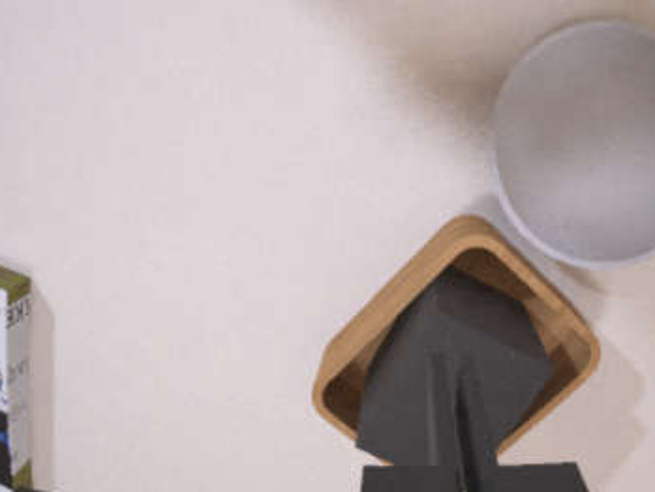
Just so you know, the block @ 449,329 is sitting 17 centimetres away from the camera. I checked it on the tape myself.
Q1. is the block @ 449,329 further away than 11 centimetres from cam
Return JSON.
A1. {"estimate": true}

